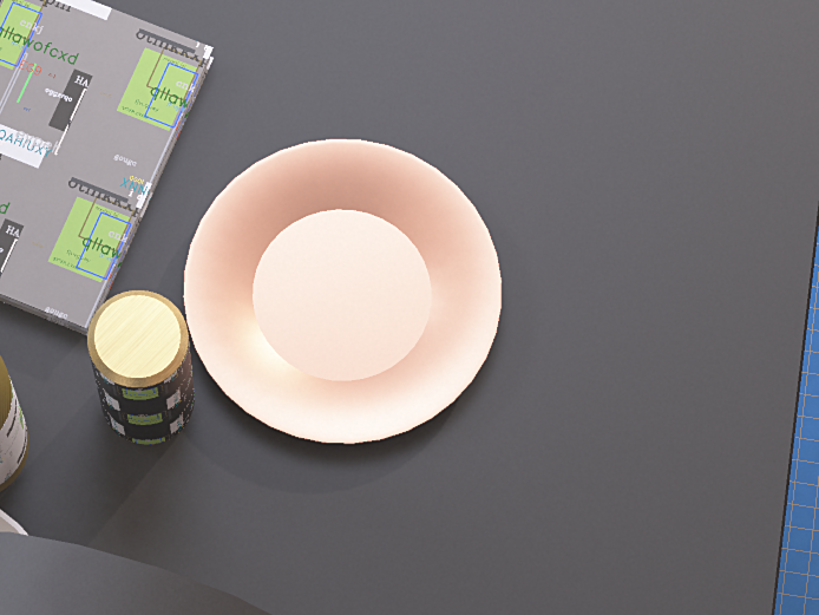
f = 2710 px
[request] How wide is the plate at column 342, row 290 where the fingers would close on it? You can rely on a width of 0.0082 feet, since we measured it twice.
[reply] 0.0082 feet can't be right. It looks like about 0.6 feet.
